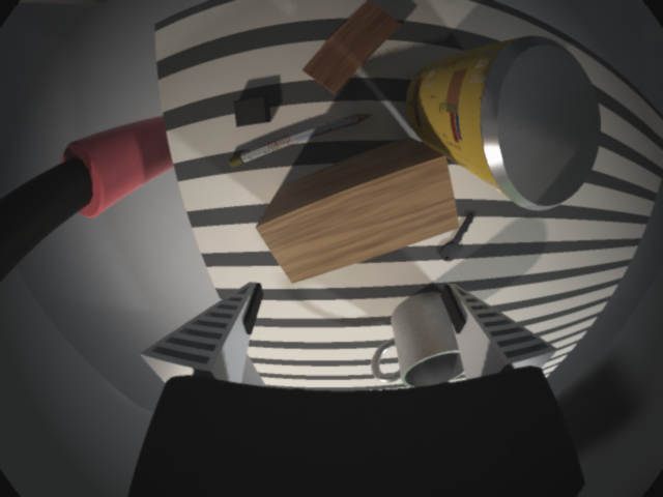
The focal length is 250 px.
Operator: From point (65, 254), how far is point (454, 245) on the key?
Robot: 95 inches
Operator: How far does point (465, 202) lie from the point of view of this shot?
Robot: 8 inches
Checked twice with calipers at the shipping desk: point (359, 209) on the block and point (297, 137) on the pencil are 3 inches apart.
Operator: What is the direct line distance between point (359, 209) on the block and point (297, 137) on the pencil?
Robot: 3 inches
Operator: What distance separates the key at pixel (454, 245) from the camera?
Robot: 8 inches
